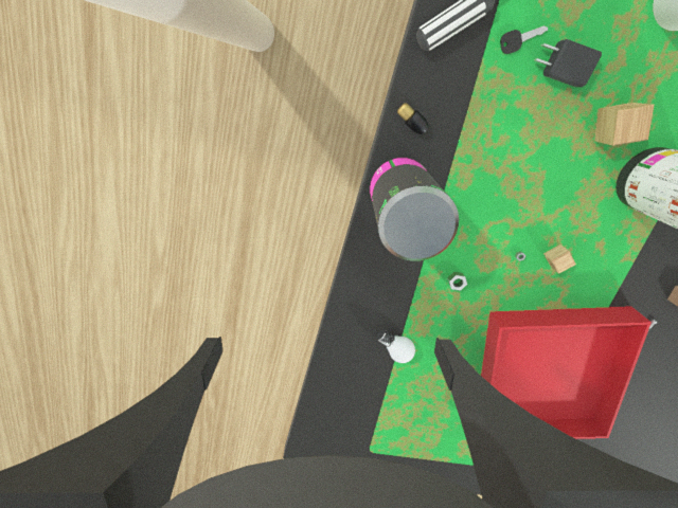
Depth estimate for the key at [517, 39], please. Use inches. 13.6 in
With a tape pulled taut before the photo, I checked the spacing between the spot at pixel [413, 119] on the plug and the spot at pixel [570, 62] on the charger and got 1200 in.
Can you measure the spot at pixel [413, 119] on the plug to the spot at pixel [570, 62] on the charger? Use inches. I think there's been a mix-up: it looks like 5.8 in, not 1200 in.
